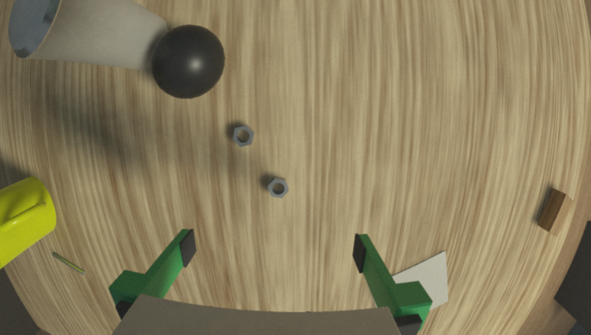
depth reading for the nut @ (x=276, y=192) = 0.218 metres
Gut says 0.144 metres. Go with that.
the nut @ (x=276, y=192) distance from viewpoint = 0.218 metres
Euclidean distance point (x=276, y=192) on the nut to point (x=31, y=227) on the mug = 0.307 metres
